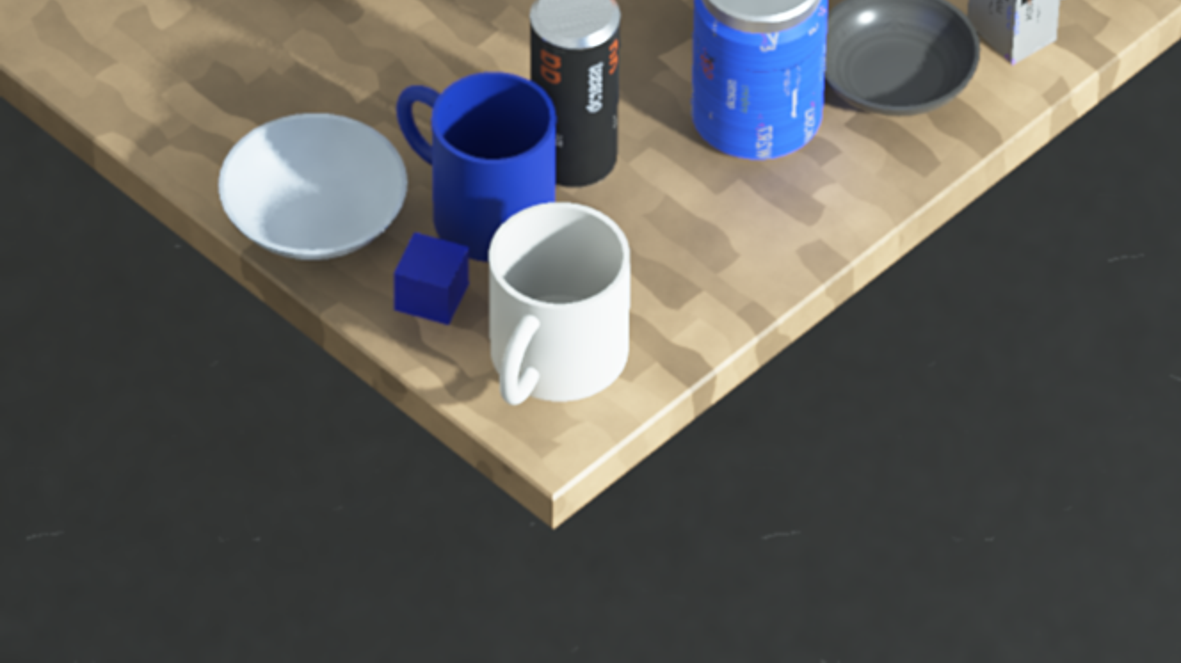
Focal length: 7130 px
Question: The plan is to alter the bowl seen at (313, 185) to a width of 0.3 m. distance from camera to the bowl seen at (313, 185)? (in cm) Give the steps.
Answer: Physical span ~ 11.1 cm
Opposite edges: (219, 186), (406, 186)
Apparent span = 406 - 219 = 187 px
Depth = focal length * physical span / apparent span = 7130 * 11.1 / 187 = 423.2 cm
